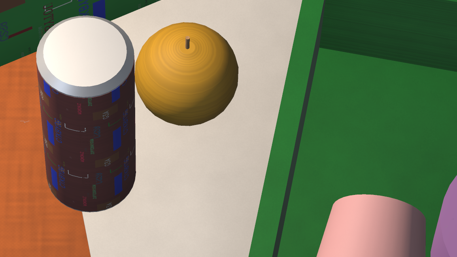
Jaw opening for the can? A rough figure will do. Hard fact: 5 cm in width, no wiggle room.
5 cm
